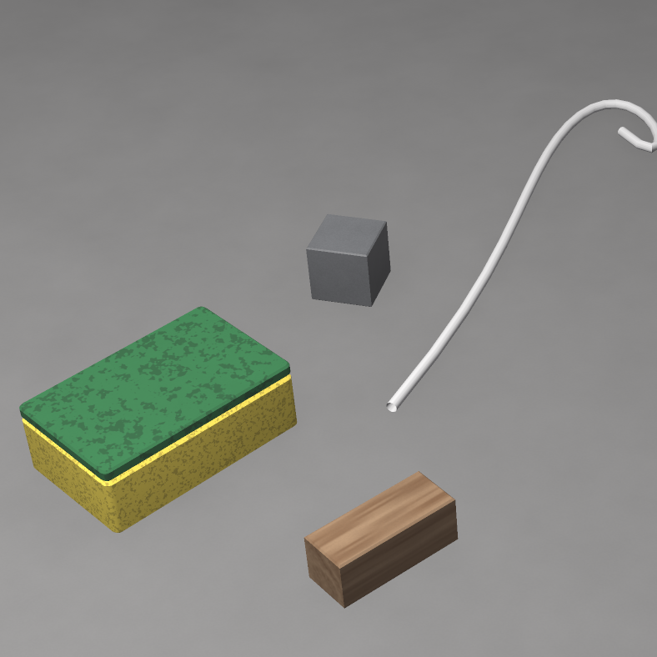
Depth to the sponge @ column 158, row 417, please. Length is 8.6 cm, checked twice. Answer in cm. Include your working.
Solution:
Actual size = 8.6 cm (from the question)
Edges: (51, 480), (266, 348)
Size in pixels = sqrt((266 - 51)**2 + (480 - 348)**2) = 252 px
Focal length ~ 1870 px
Depth = focal length * actual size / size in pixels = 1870 * 8.6 / 252 = 63.8 cm
